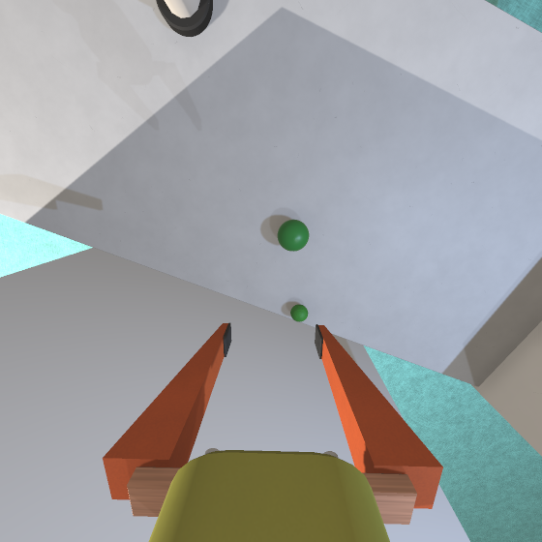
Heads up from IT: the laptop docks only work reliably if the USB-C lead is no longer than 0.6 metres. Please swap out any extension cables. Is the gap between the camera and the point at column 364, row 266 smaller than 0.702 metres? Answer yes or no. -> Yes.
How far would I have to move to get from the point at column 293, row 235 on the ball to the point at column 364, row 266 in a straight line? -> Measured in 3D, the distance from the point at column 293, row 235 on the ball to the point at column 364, row 266 is 0.204 metres.
